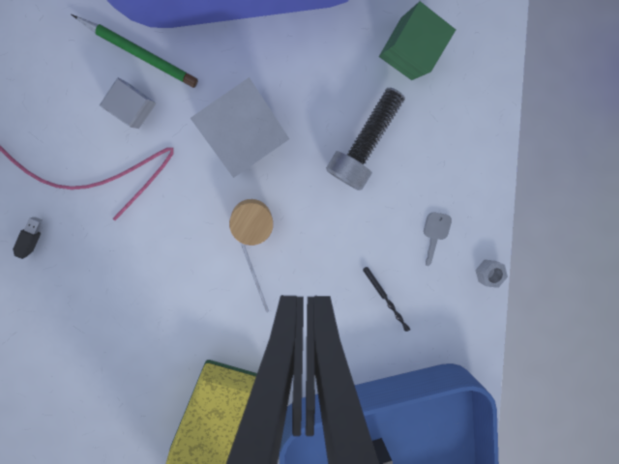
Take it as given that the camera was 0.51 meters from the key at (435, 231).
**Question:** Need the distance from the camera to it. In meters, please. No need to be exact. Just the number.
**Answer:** 0.51

